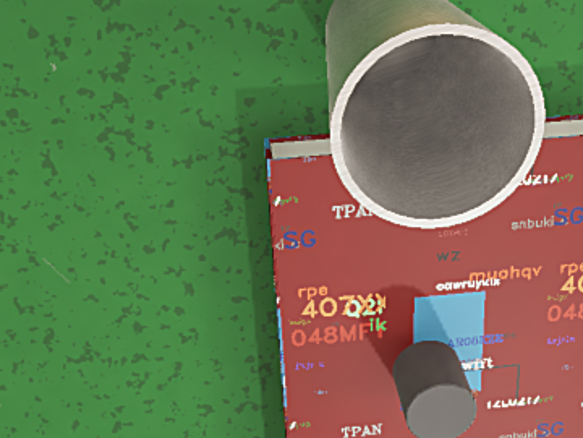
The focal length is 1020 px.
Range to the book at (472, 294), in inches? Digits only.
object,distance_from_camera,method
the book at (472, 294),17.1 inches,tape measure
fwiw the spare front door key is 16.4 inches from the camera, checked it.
17.1

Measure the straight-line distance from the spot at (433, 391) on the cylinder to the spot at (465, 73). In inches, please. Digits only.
5.2

